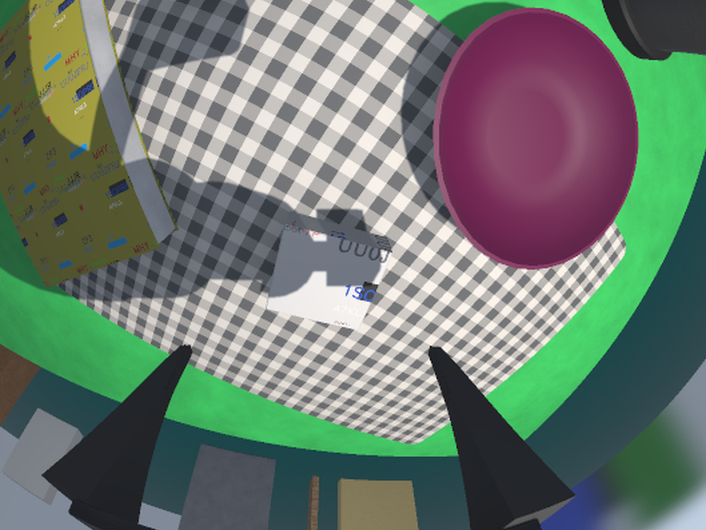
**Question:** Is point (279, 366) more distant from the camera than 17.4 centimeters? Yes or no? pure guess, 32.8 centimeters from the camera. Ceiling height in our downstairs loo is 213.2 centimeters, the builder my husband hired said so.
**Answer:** yes

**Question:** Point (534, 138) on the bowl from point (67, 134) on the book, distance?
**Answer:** approximately 30.9 centimeters

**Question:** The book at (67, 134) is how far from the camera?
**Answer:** approximately 12.6 centimeters

